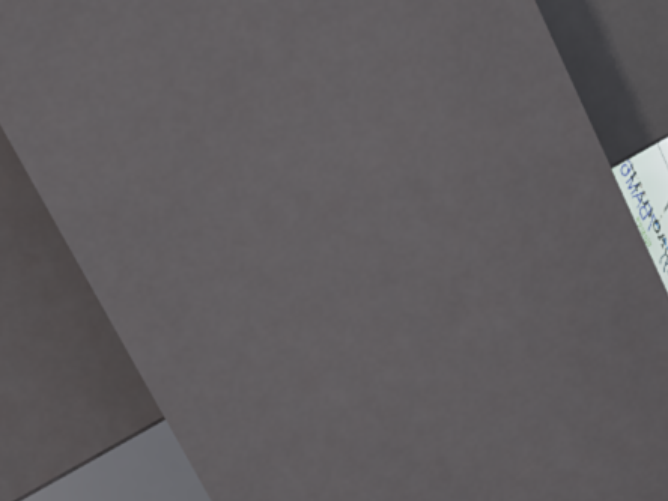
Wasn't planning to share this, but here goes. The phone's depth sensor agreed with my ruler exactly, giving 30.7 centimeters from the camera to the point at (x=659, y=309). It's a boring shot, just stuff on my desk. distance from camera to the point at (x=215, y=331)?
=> ~29.4 centimeters
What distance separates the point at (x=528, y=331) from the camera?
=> ~30.4 centimeters
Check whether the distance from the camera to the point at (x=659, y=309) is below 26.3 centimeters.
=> No
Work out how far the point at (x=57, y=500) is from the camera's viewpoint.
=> ~56.4 centimeters
